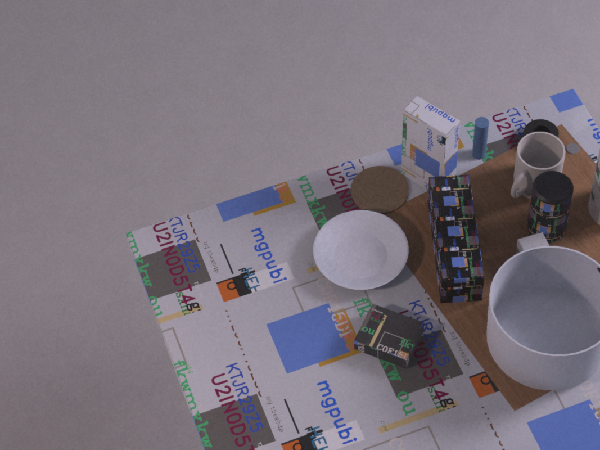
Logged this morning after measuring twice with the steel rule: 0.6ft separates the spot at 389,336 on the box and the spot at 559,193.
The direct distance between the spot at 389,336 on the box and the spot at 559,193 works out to 0.6ft.
